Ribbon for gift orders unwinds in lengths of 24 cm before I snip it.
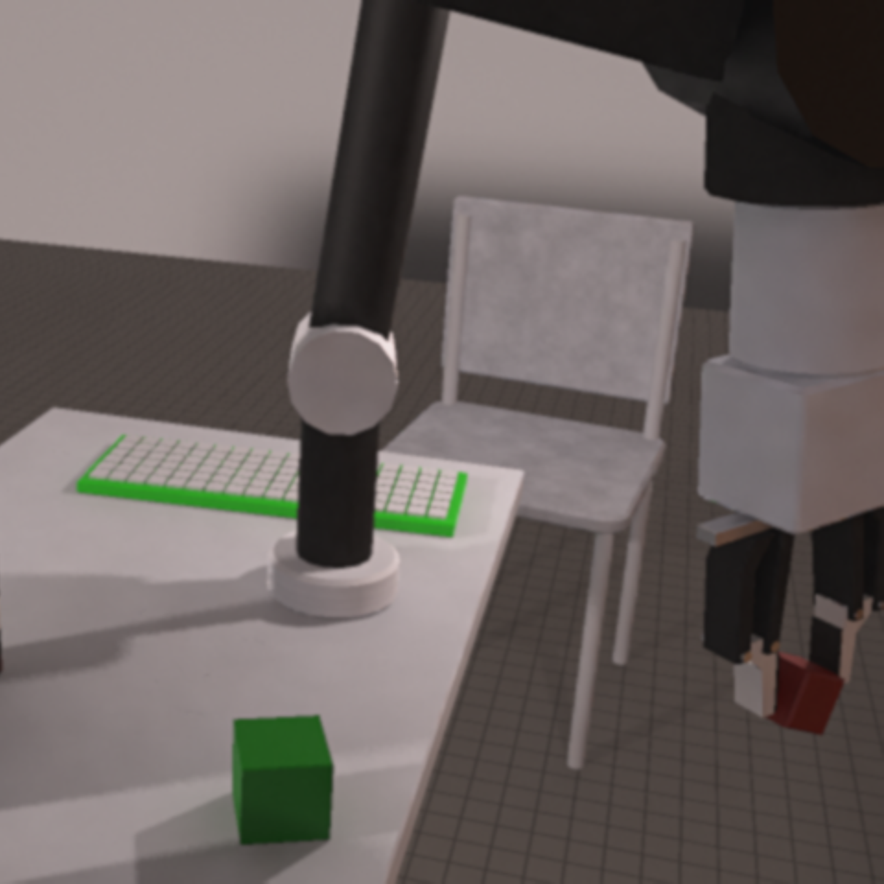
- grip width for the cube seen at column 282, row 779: 5.8 cm
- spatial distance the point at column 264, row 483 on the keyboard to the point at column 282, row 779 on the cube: 51 cm
